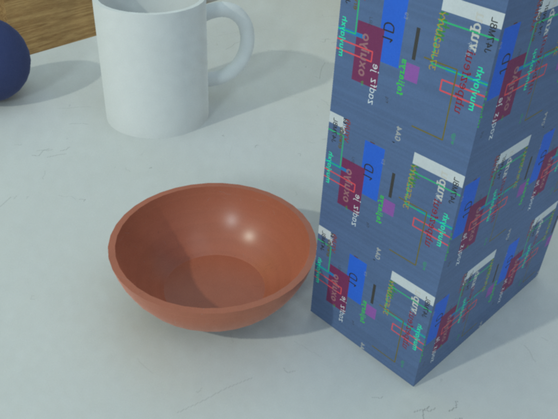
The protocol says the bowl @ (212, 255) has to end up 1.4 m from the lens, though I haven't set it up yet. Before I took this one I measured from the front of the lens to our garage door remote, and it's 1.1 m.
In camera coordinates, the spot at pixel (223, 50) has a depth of 0.547 m.
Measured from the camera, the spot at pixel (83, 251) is 0.331 m away.
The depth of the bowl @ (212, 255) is 0.327 m.
